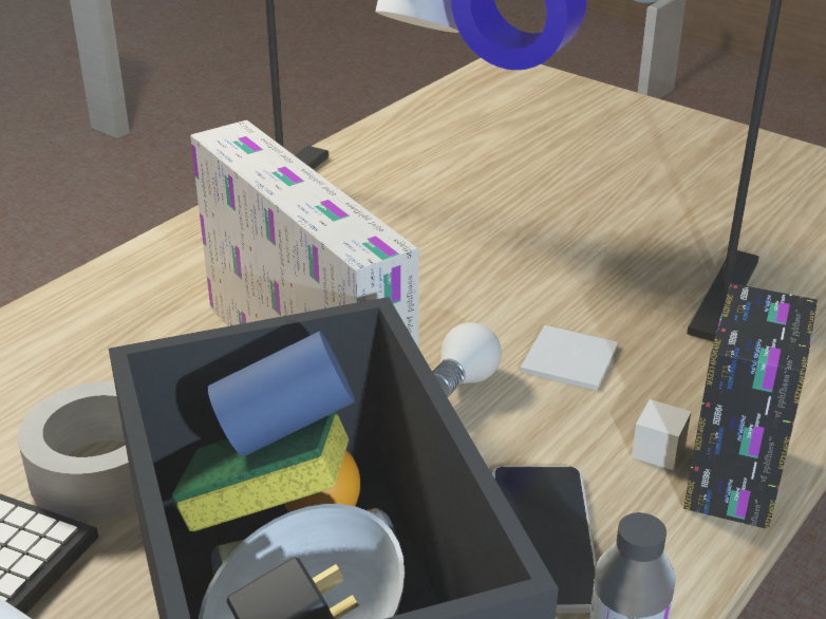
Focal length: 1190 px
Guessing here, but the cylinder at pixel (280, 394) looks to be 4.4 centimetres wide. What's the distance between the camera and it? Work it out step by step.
Actual size ≈ 5.2 cm
Endpoints: (262, 359), (297, 430)
Size in pixels = sqrt((297 - 262)^2 + (430 - 359)^2) = 79 px
Depth = focal length * actual size / size in pixels = 1190 * 5.2 / 79 = 78.3 cm
